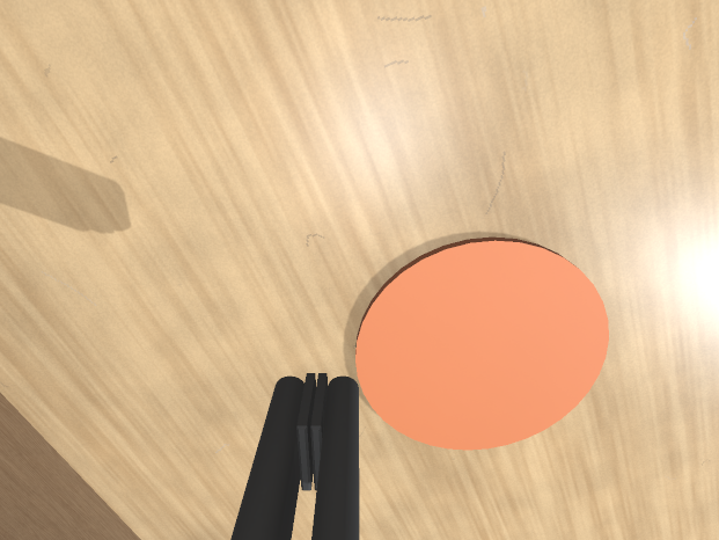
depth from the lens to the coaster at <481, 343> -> 16 centimetres.
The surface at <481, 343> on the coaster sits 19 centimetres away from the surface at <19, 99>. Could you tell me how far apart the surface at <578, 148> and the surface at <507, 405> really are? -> 11.1 centimetres.
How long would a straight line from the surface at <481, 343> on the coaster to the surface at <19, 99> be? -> 19 centimetres.
